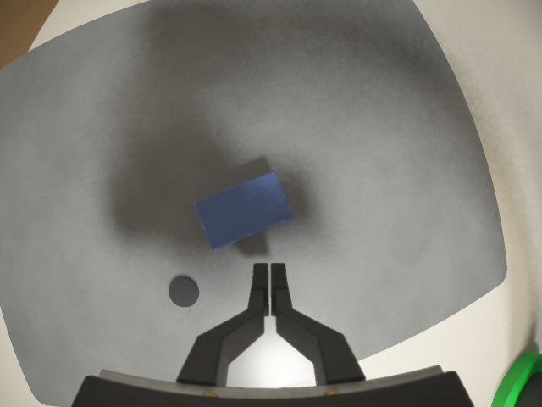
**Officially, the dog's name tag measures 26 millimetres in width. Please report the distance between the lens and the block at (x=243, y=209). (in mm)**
143 millimetres or so.

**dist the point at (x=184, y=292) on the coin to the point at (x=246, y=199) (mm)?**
About 66 millimetres apart.

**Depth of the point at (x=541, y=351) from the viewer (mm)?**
The point at (x=541, y=351) sits about 175 millimetres away.

